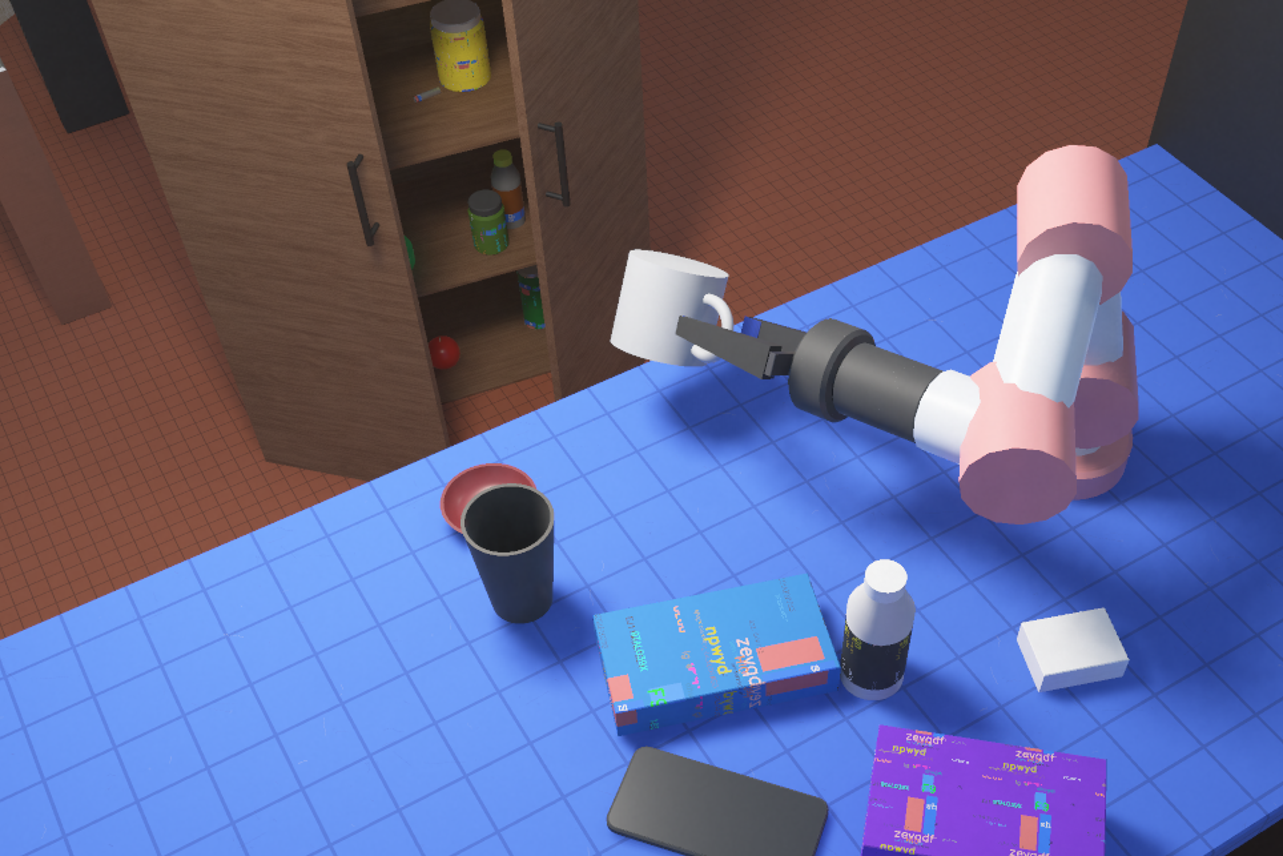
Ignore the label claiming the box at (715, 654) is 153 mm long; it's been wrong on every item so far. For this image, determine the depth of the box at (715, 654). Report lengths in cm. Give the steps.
Physical size ≈ 17.7 cm
Edges: (604, 676), (827, 629)
Size in the image = sqrt((827 - 604)^2 + (676 - 629)^2) = 228 px
Focal length ≈ 1440 px
Depth = focal length * physical size / size in the image = 1440 * 17.7 / 228 = 111.8 cm
